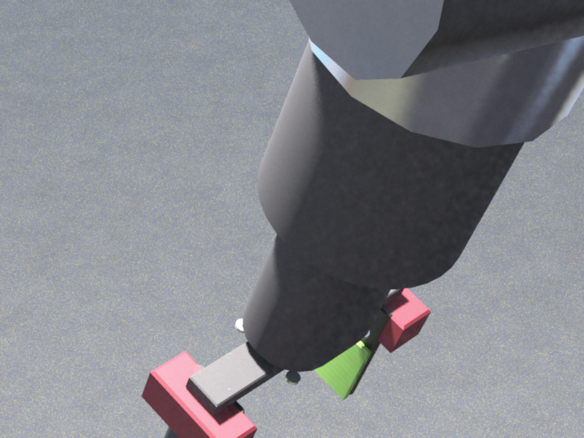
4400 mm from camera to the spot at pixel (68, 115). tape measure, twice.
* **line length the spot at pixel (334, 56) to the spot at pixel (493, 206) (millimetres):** 3500
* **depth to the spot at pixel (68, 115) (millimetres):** 4400
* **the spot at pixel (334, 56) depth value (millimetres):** 498
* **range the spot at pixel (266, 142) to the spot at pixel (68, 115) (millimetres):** 612
